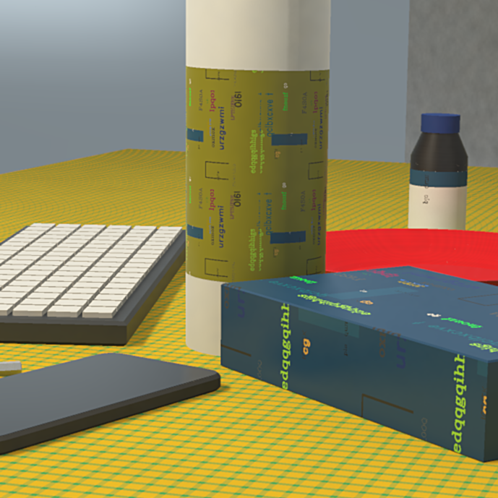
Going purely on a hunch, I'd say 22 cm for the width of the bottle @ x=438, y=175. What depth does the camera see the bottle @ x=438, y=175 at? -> 121.4 cm.
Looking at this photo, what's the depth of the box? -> 66.9 cm.
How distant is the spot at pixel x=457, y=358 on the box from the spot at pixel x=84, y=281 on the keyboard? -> 36.3 cm.
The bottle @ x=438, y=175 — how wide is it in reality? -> 4.4 cm.
